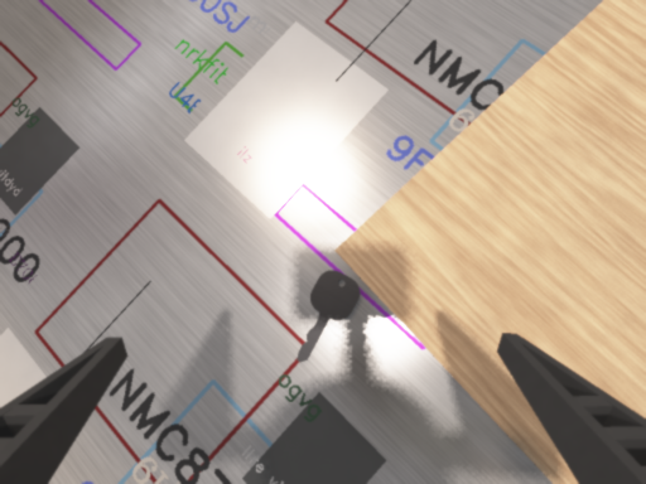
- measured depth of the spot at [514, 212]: 0.182 metres
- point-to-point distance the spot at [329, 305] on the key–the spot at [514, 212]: 0.116 metres
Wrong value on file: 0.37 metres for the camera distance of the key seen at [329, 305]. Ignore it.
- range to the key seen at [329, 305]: 0.185 metres
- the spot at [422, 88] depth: 0.202 metres
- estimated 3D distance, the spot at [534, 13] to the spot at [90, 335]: 0.34 metres
